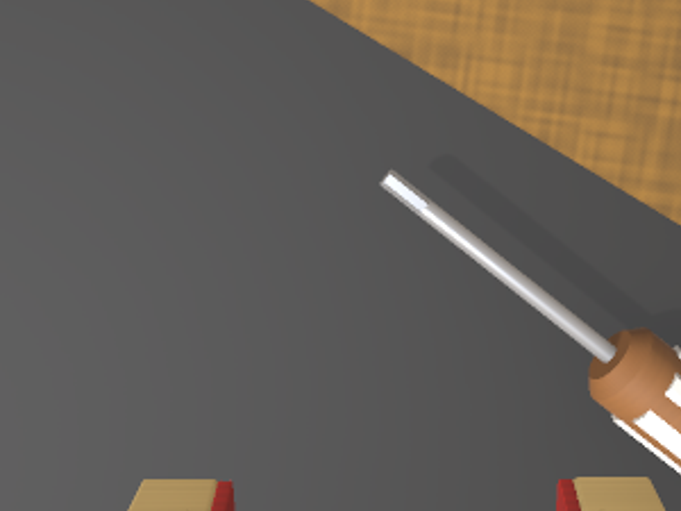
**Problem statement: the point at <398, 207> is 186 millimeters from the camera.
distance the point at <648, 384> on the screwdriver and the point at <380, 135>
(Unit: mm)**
67

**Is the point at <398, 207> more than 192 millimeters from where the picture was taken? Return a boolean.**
False

